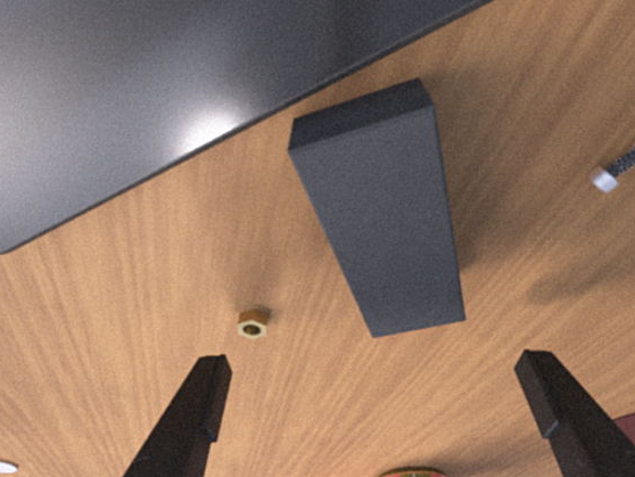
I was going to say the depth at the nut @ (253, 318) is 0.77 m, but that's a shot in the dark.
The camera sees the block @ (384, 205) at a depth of 0.074 m.
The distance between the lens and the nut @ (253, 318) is 0.121 m.
